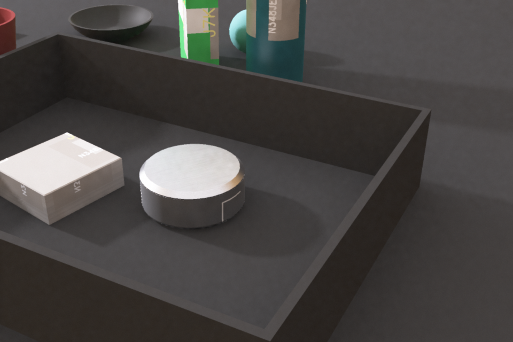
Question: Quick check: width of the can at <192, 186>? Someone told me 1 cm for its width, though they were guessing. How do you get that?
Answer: Depth: about 53.1 cm
Edge pixels: (140, 186), (244, 186)
Apparent size = 244 - 140 = 104 px
Focal length: about 670 px
Physical size = depth * apparent size / focal length = 53.1 * 104 / 670 = 8.2 cm
